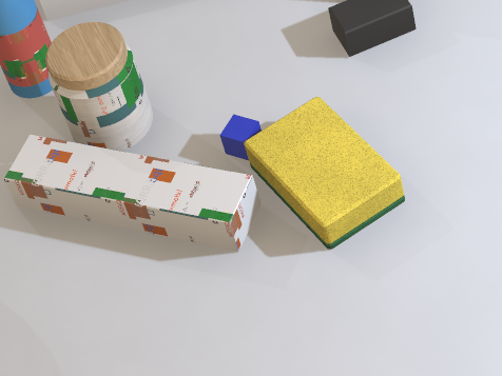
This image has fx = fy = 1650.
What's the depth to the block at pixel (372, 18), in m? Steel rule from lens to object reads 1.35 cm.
1.35 cm can't be right. It looks like about 1.35 m.
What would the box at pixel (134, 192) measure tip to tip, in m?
Somewhere around 0.2 m.
